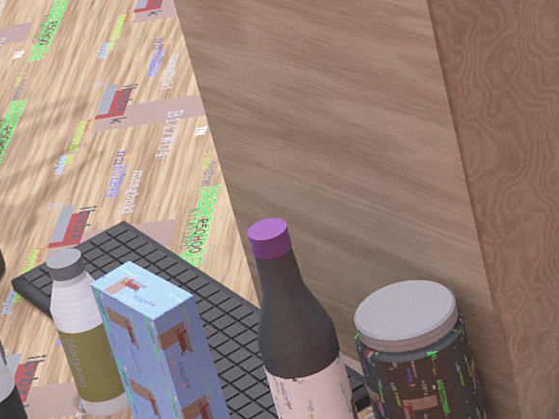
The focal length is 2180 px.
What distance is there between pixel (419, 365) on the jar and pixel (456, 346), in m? 0.03 m.
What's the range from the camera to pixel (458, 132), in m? 1.58 m.
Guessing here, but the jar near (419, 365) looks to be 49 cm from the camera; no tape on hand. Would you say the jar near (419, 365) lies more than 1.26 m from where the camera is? Yes.
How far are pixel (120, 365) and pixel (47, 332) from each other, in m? 0.29 m.
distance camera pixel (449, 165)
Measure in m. 1.6 m.
